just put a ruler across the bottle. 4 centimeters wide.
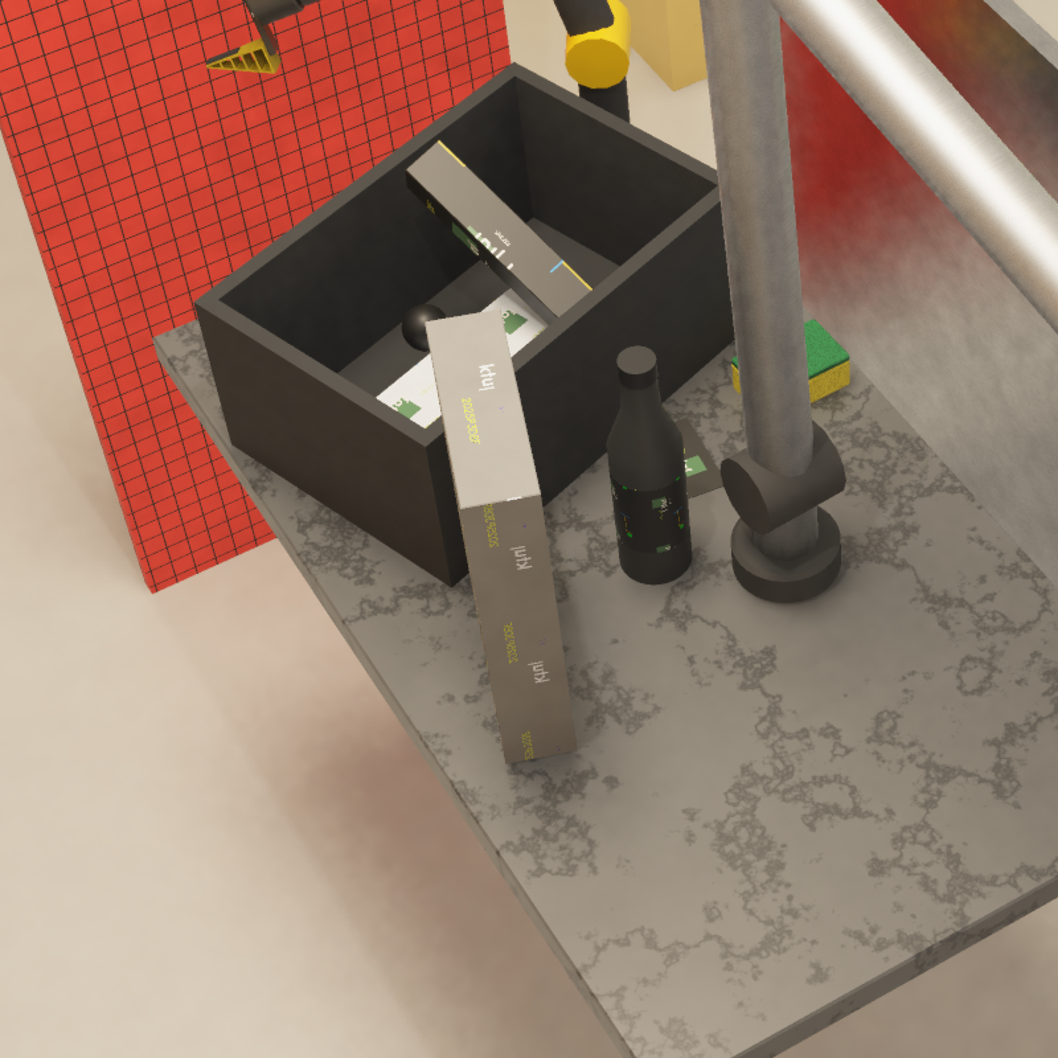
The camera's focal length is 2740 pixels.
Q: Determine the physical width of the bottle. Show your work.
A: Physical span: about 4.0 cm, as given
Answer: 4.0 cm
